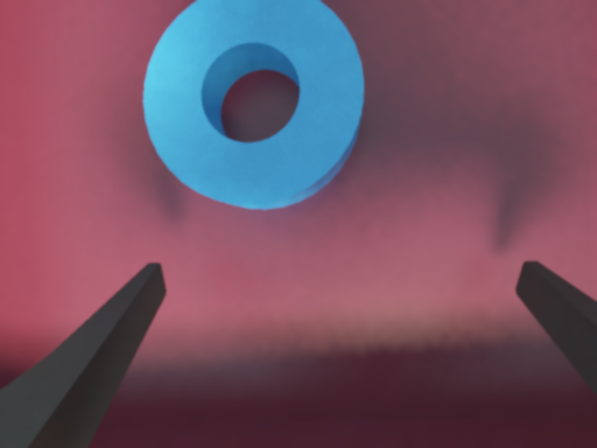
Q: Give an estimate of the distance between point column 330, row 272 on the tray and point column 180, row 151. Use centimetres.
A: 6.5 centimetres
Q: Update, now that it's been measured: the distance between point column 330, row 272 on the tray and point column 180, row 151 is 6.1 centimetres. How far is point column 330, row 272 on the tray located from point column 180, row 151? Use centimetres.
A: 6.1 centimetres
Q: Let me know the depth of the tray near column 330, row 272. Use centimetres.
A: 12.2 centimetres
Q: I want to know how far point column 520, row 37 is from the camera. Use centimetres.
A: 11.7 centimetres
